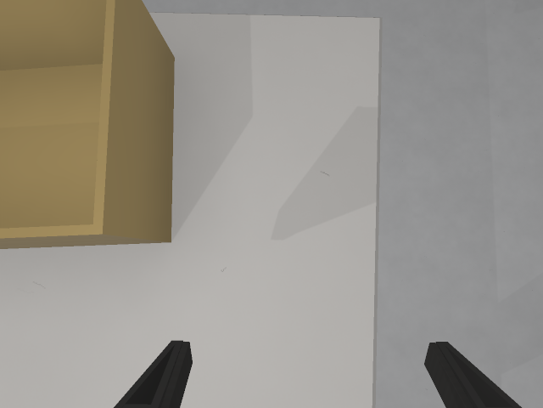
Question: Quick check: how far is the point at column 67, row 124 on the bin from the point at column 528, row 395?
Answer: 97.6 cm

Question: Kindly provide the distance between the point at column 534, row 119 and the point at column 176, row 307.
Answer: 99.8 cm

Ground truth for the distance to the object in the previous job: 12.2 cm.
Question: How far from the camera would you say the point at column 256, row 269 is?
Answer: 14.6 cm

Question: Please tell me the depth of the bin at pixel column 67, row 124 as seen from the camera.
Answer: 16 cm

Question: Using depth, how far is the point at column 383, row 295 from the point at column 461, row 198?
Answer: 30.8 cm

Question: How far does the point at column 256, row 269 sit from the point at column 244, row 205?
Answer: 3.1 cm

